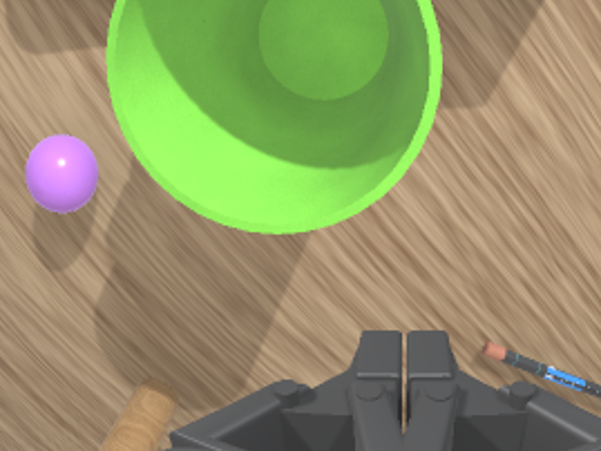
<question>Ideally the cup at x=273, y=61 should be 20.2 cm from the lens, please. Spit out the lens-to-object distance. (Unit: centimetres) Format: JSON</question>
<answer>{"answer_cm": 22.8}</answer>
